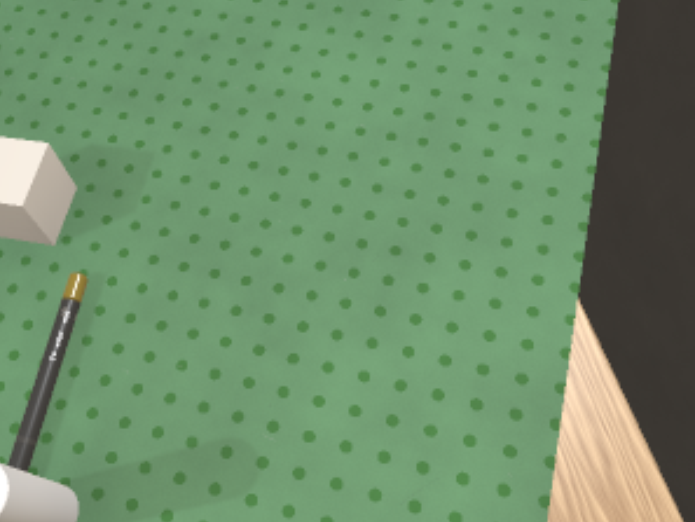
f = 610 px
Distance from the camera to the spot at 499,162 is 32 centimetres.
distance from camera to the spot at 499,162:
32 centimetres
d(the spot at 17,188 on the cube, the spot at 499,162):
22.9 centimetres
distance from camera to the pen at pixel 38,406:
24.3 centimetres
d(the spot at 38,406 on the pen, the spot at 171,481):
6.8 centimetres
